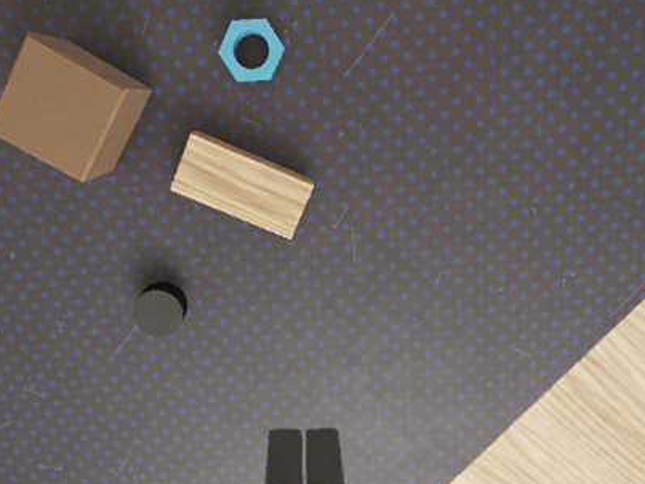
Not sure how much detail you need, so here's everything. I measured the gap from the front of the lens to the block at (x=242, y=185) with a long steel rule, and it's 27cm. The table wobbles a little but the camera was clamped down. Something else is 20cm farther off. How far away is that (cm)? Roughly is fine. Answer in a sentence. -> It works out to 47cm.
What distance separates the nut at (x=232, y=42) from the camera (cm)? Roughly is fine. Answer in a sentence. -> The depth is 26cm.
